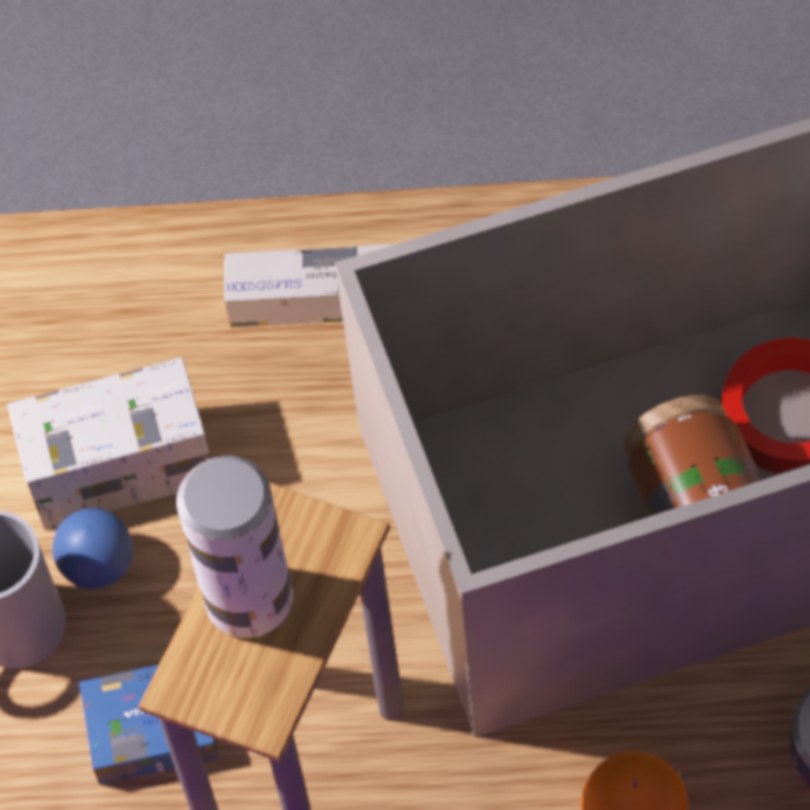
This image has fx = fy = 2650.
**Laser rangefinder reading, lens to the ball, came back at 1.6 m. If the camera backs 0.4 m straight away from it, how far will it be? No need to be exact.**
2 m.

